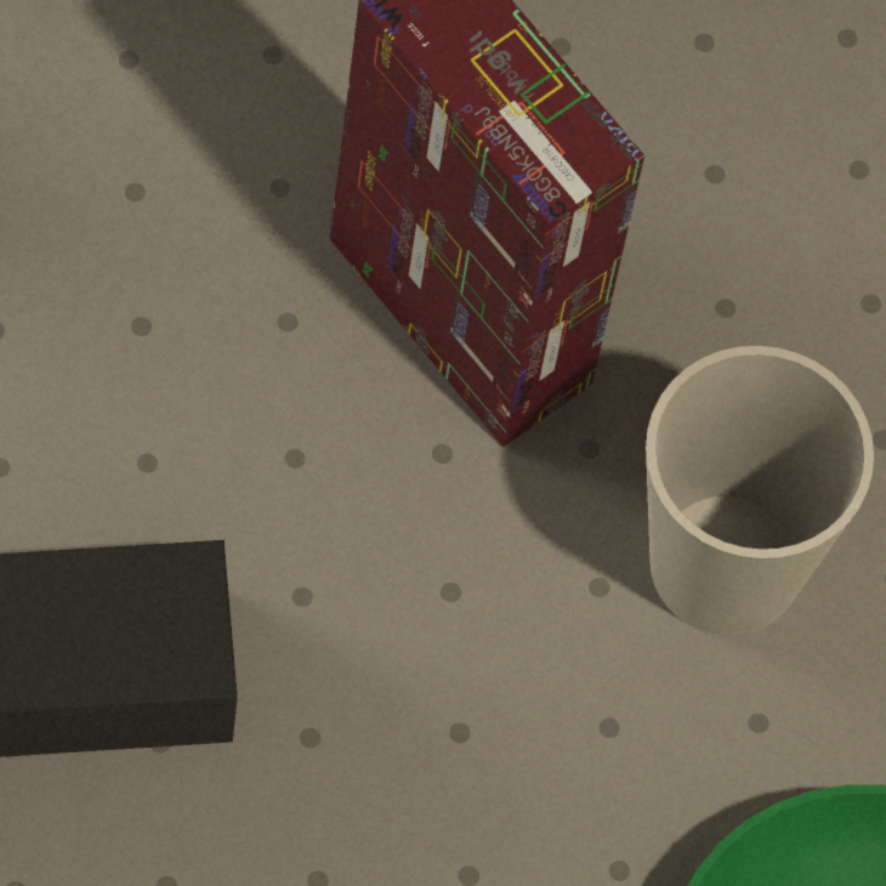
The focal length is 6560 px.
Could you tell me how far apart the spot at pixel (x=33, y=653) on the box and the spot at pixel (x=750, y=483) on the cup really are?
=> 0.25 m
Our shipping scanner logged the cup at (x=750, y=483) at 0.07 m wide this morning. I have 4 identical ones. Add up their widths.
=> 0.28 m
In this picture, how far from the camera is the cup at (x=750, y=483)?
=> 2.18 m
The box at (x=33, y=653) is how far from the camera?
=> 2.12 m
